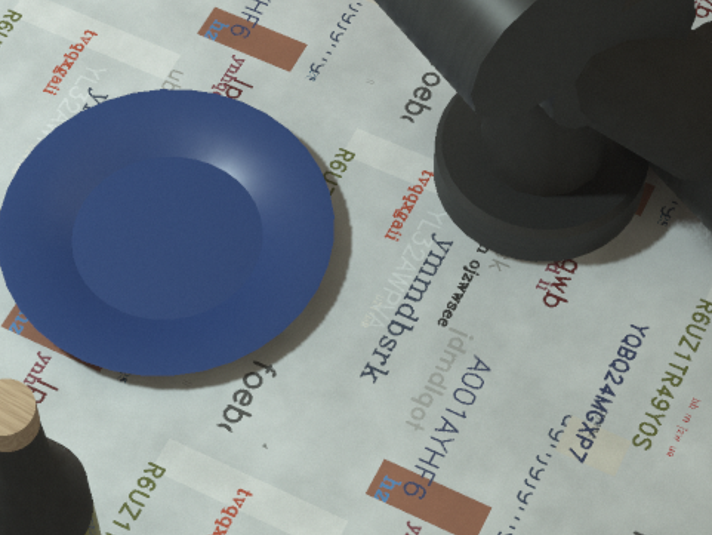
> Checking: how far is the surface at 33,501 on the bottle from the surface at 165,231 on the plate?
0.305 metres
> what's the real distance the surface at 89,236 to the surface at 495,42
0.358 metres
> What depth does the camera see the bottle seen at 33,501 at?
1.052 metres
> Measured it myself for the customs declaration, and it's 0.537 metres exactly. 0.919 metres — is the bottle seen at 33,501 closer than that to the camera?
yes
